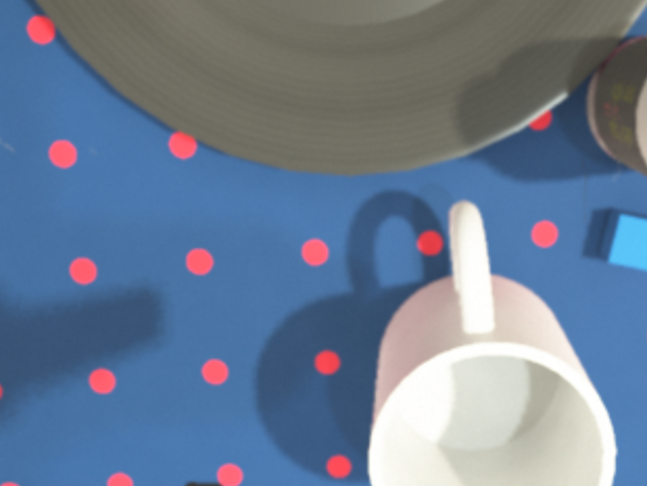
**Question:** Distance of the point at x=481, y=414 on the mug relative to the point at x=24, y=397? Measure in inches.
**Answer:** 7.3 inches

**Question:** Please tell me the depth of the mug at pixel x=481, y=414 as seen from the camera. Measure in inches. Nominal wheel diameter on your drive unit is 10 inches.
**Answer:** 17 inches

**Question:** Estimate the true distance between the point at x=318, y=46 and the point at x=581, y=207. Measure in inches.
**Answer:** 4.7 inches

